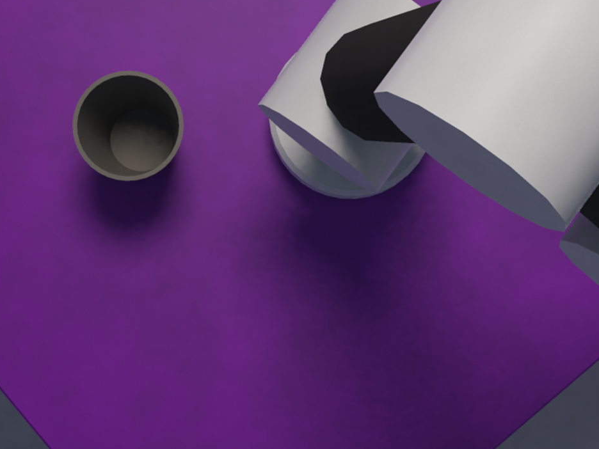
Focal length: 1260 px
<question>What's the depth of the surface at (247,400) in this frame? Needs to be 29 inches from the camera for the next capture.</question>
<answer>36.8 inches</answer>
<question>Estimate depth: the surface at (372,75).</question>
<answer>24.5 inches</answer>
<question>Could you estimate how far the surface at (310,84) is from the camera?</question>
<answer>29.4 inches</answer>
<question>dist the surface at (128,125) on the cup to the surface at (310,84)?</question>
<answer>9.3 inches</answer>
